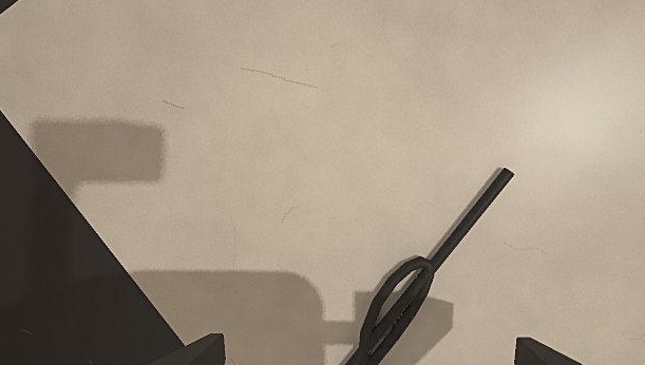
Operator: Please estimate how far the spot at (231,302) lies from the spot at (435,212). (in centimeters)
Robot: 10.2 centimeters
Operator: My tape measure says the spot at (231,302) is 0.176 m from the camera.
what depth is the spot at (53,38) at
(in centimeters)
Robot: 16.9 centimeters
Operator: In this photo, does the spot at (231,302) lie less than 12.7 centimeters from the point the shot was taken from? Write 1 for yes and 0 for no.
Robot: 0
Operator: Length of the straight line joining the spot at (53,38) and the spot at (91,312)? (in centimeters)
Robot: 12.8 centimeters
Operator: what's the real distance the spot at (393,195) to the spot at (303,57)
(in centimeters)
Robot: 7.2 centimeters
